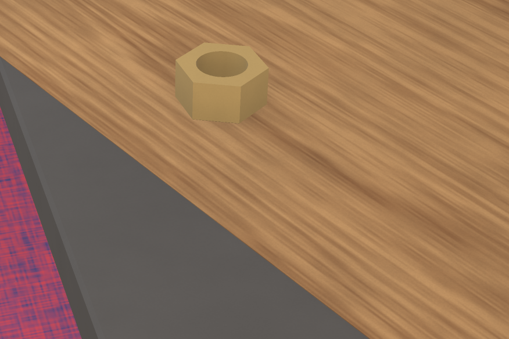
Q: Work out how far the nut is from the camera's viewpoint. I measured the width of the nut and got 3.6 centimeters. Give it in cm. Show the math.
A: Actual size ≈ 3.6 cm (your figure)
Edge pixels: (175, 79), (267, 86)
Size in pixels = √((267 − 175)² + (86 − 79)²) = 92 px
Focal length ≈ 1360 px
Distance = focal length × actual size ÷ size in pixels = 1360 × 3.6 ÷ 92 = 53.2 cm
